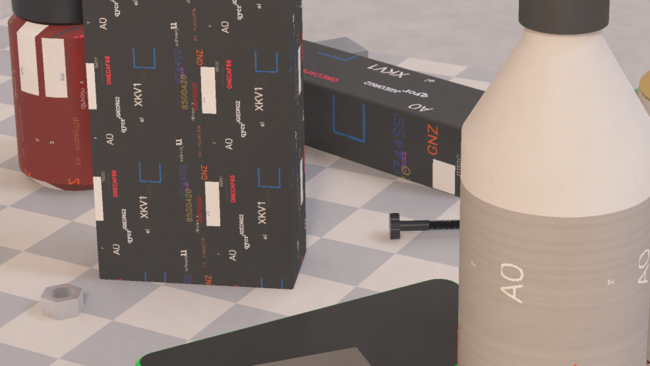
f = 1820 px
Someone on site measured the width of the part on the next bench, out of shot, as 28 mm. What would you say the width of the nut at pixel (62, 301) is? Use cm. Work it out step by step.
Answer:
Depth ~ 76.8 cm
Endpoints: (41, 303), (82, 300)
Apparent size = sqrt((82 - 41)**2 + (303 - 300)**2) = 41 px
Real size = depth * apparent size / focal length = 76.8 * 41 / 1820 = 1.7 cm
